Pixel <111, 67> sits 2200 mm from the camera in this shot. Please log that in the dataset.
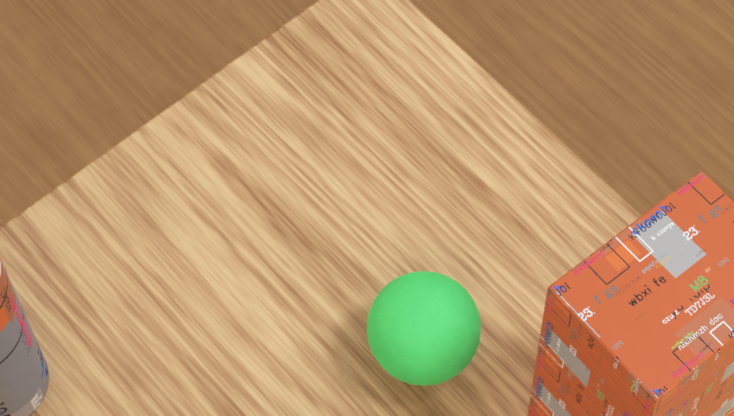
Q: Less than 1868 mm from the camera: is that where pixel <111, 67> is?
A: no
